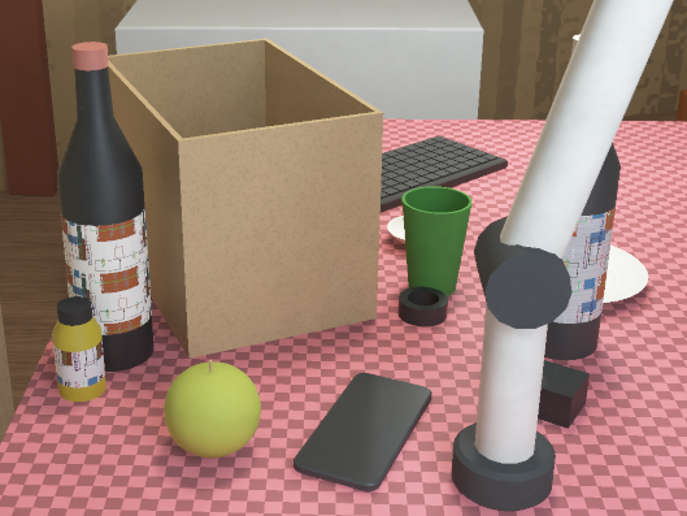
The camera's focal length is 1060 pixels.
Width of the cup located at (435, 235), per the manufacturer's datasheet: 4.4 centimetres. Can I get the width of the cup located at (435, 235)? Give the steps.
Actual size = 4.4 cm (your figure)
So the width is 4.4 cm.
